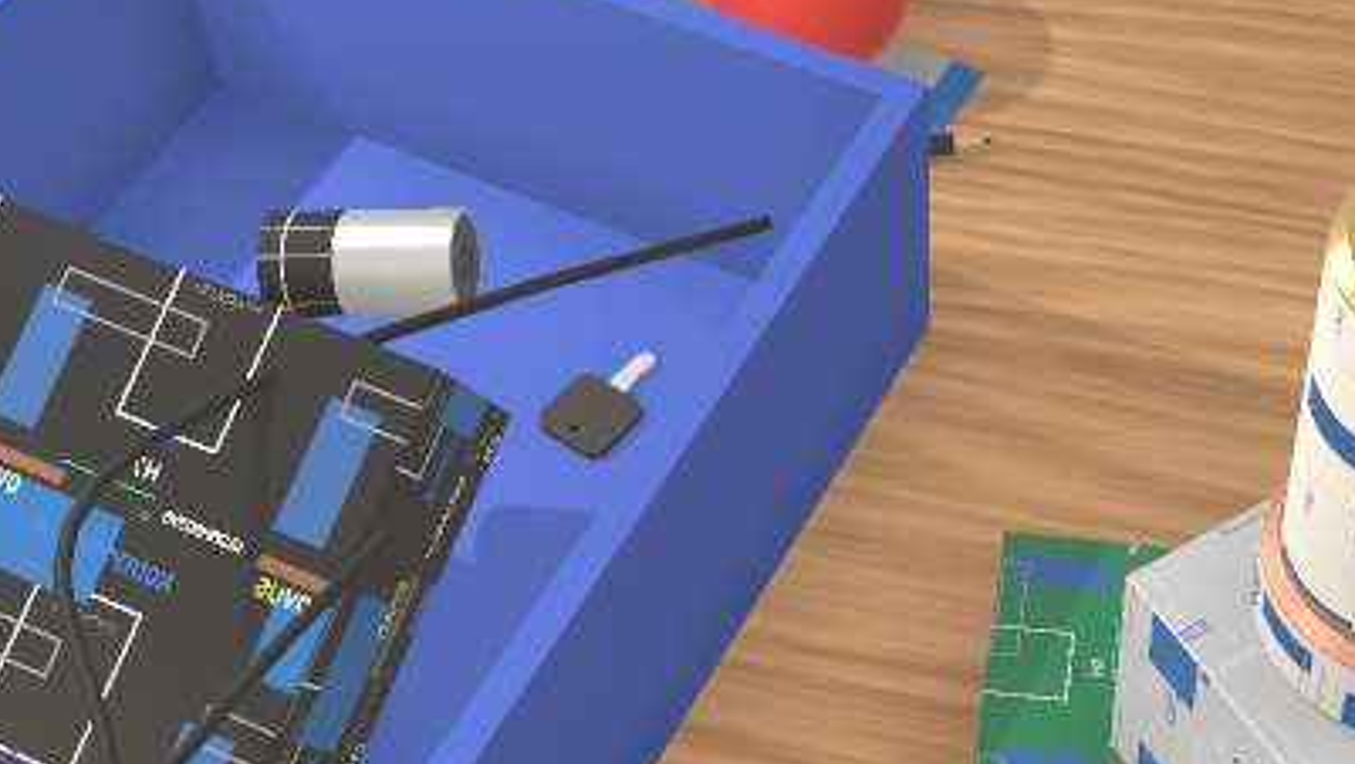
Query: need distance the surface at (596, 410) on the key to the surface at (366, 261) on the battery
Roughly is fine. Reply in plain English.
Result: I get 13 centimetres.
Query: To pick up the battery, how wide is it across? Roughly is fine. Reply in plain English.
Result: 3 centimetres wide.
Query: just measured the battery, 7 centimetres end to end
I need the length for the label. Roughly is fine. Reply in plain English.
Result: That's given as 7 centimetres.
